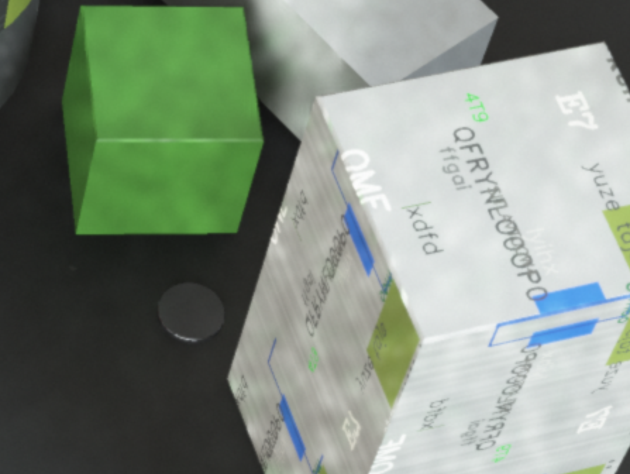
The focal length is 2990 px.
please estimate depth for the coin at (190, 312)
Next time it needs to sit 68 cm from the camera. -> Approximately 78.7 cm
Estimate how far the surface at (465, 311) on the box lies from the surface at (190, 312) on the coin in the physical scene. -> Approximately 15.1 cm
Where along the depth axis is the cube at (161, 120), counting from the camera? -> Approximately 76.8 cm
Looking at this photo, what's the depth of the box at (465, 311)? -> Approximately 65.2 cm
